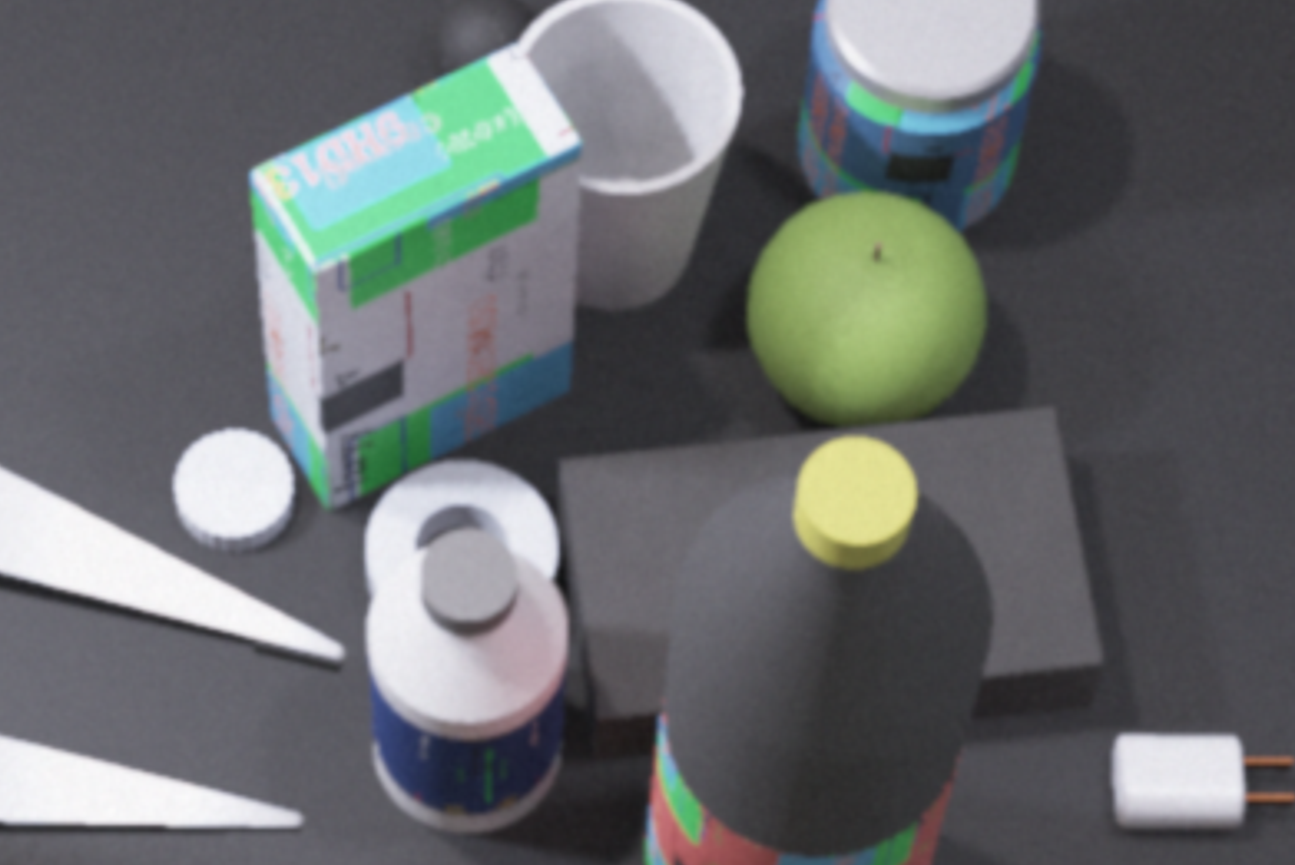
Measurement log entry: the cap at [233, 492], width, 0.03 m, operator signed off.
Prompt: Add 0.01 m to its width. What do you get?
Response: 0.04 m.

